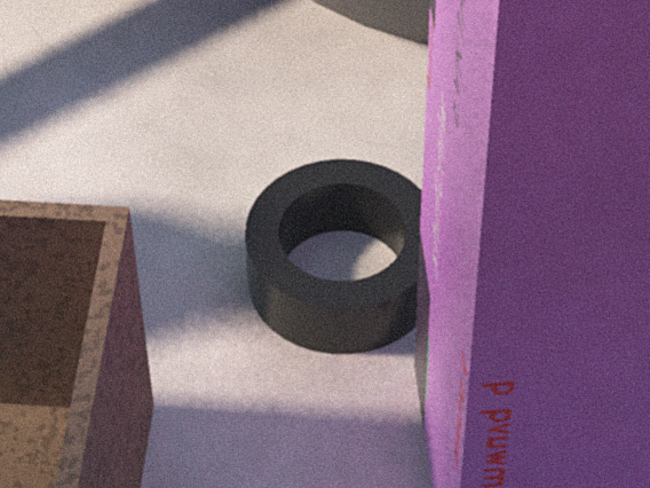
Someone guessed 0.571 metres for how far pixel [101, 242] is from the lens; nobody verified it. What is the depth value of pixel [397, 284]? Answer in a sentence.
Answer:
Along the camera's viewing axis, pixel [397, 284] is 0.507 metres out.
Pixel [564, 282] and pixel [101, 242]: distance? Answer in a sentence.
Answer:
Between pixel [564, 282] and pixel [101, 242], the distance is 0.121 metres.
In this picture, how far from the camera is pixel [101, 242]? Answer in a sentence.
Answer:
Seen from the camera, pixel [101, 242] lies at a depth of 0.453 metres.
